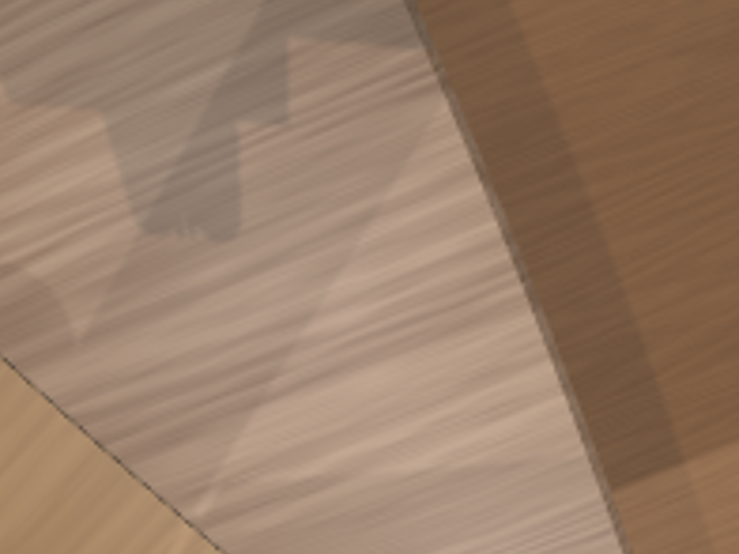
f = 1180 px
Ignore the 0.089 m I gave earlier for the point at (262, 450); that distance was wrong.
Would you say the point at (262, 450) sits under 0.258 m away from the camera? Yes
